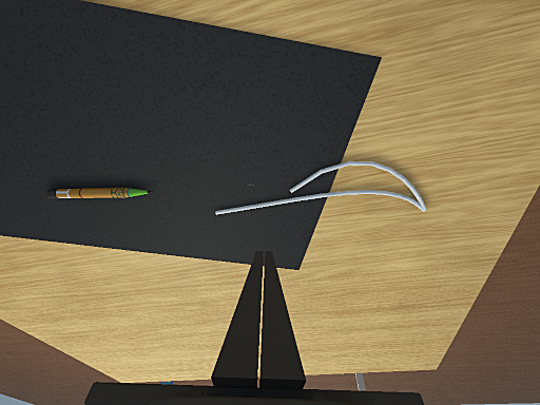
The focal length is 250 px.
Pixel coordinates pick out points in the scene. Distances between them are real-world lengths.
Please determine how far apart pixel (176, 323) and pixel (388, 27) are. About 46.9 cm, straight-line.
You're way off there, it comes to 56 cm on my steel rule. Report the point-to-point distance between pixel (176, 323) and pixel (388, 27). I get 56 cm.
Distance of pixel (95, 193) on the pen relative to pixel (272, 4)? Straight line: 25.5 cm.
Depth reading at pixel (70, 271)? The depth is 39.9 cm.
